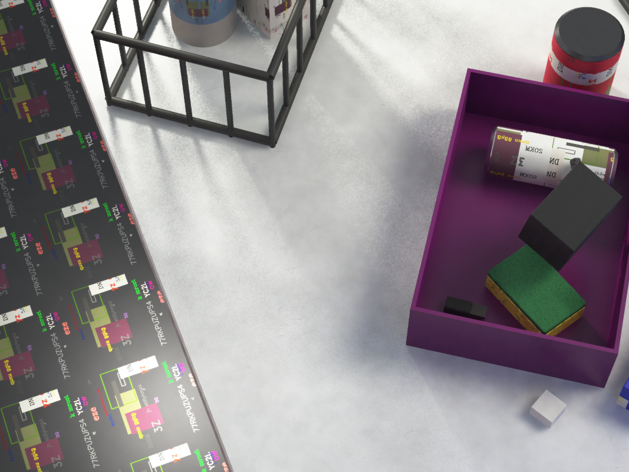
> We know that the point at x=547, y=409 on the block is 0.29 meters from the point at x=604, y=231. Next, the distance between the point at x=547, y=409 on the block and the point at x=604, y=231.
No need to estimate: it's 0.29 meters.
